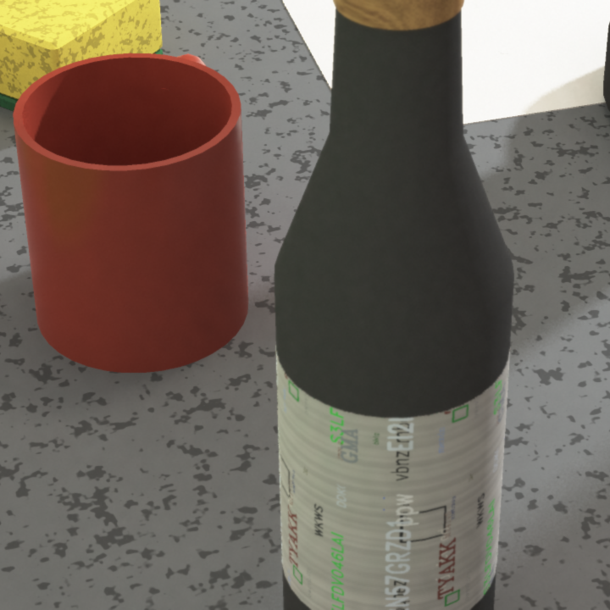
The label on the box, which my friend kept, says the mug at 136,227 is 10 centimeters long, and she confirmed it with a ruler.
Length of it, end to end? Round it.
10 centimeters
